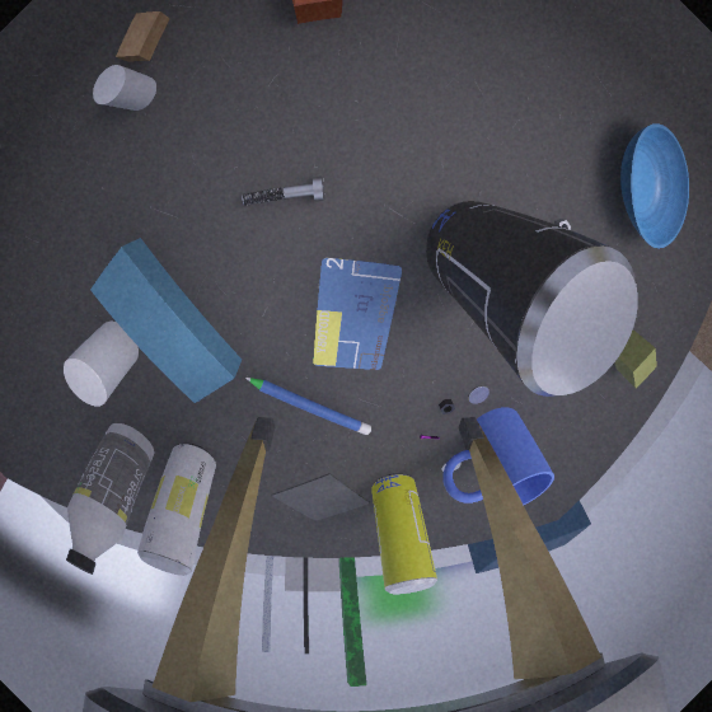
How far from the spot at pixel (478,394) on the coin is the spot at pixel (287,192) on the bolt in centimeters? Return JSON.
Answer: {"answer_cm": 23.2}
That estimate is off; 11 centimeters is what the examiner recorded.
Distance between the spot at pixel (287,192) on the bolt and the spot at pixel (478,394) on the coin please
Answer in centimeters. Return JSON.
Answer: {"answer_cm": 11}
